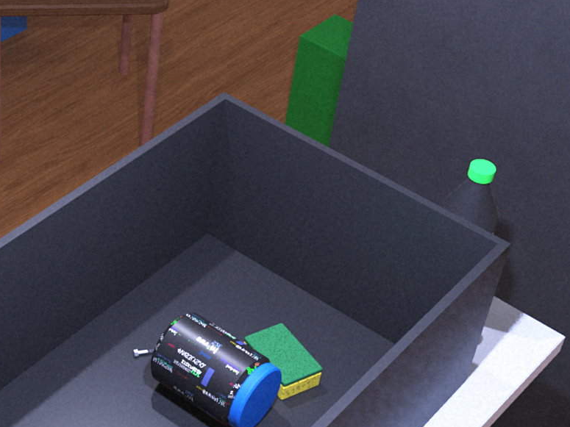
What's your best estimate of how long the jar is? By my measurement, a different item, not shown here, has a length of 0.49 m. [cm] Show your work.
Depth ~ 151.6 cm
Edges: (162, 335), (269, 407)
Apparent span = sqrt((269 - 162)**2 + (407 - 335)**2) = 129 px
Focal length ~ 1350 px
Physical span = depth * apparent span / focal length = 151.6 * 129 / 1350 = 14.5 cm
